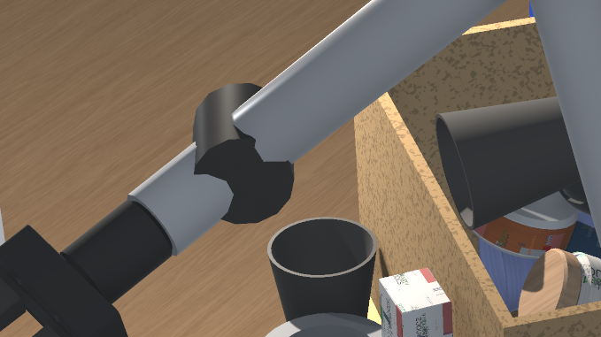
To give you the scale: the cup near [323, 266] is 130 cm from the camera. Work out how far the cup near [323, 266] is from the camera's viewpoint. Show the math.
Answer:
Depth = 130.0 cm, as given
So the depth is 130.0 cm.
